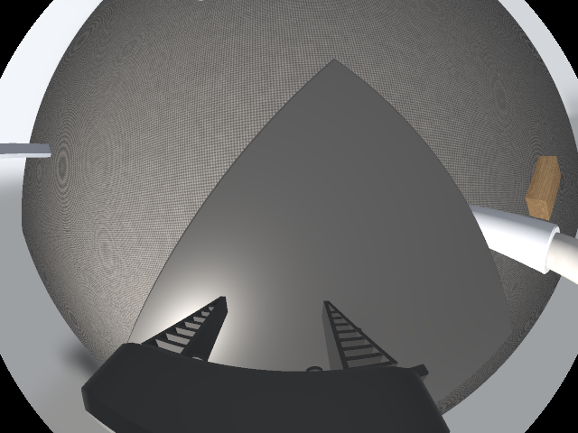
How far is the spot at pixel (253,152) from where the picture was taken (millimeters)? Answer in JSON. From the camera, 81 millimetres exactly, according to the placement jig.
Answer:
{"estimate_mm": 81}
